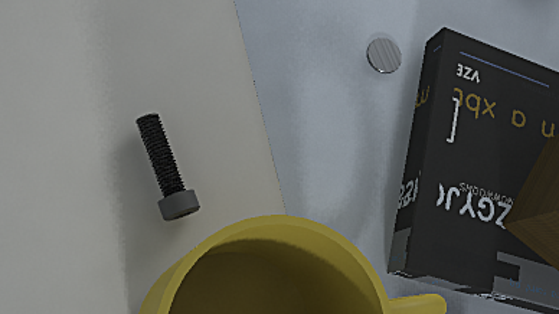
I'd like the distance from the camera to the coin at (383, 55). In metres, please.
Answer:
0.328 m
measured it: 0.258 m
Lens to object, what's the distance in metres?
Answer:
0.258 m
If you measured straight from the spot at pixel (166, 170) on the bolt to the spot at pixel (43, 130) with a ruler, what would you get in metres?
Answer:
0.04 m
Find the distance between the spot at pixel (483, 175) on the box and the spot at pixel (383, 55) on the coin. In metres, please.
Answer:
0.061 m
